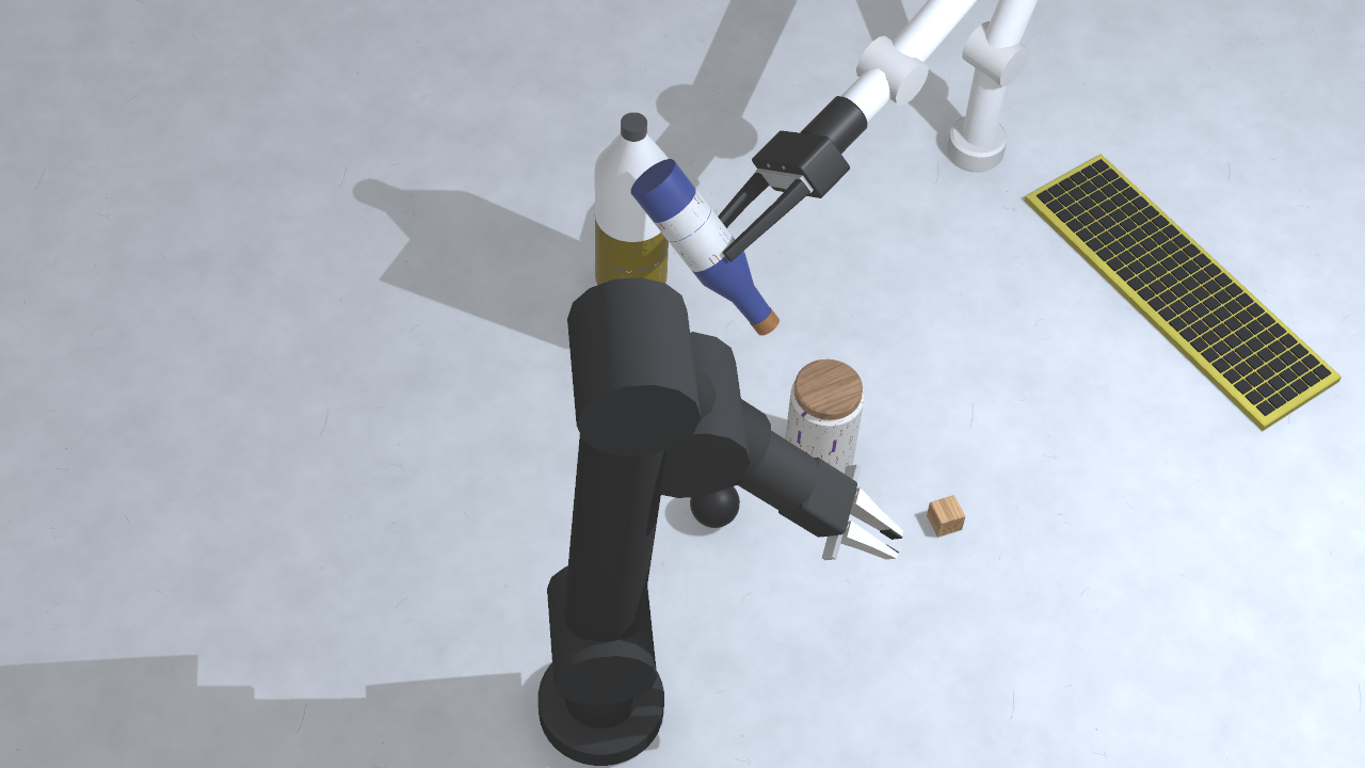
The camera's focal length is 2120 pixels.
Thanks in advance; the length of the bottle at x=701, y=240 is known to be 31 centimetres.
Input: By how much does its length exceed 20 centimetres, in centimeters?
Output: 11
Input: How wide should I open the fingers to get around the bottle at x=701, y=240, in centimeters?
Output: 8
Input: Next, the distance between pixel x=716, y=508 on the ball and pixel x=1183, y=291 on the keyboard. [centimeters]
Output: 89
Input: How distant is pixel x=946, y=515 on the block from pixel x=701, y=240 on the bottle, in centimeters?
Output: 55
